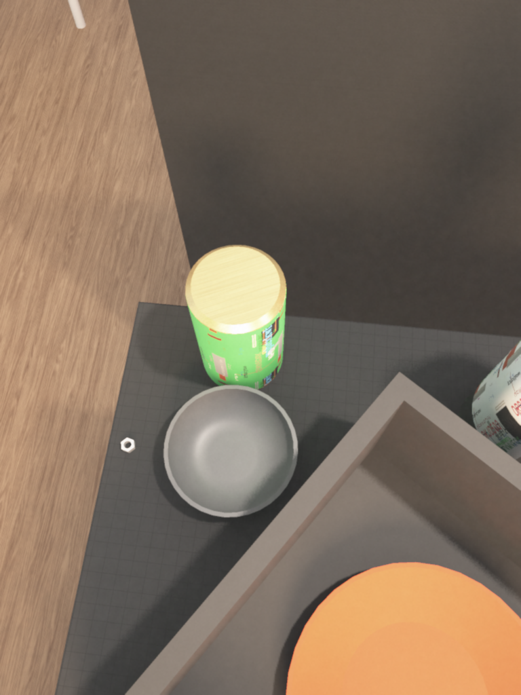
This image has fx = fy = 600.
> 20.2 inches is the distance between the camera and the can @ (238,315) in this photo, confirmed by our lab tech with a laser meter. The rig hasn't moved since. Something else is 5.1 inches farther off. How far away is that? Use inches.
25.3
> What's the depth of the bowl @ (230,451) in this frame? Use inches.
24.7
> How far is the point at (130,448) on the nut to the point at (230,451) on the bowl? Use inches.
4.1
